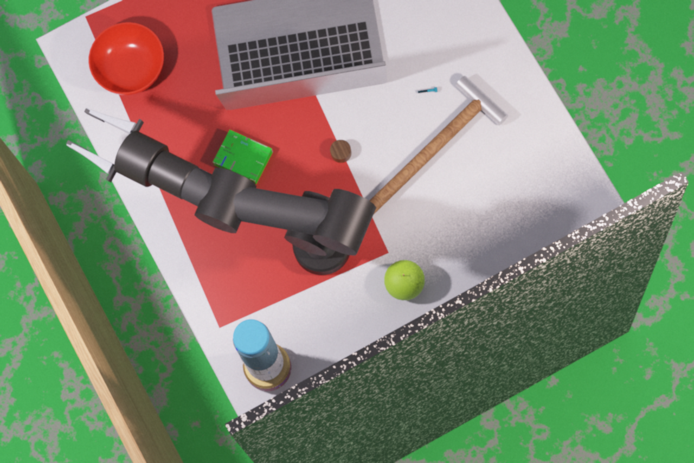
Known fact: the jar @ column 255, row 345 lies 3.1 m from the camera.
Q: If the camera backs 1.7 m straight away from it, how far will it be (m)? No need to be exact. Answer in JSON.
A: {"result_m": 4.8}
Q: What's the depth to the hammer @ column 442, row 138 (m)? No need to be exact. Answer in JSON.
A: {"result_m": 3.5}
